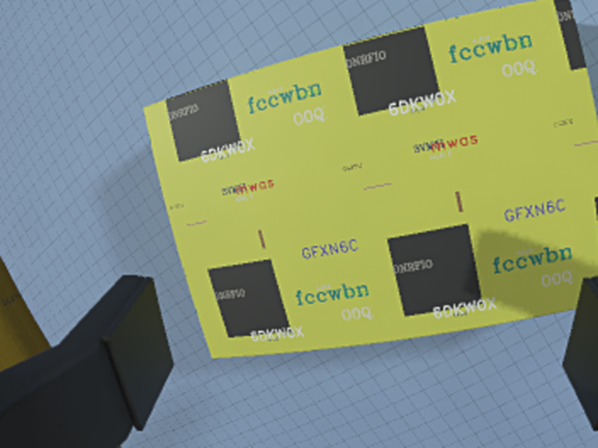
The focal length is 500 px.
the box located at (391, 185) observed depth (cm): 17.5
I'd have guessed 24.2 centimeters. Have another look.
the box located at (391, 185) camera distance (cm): 17.5
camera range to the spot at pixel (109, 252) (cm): 28.9
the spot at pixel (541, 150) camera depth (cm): 15.5
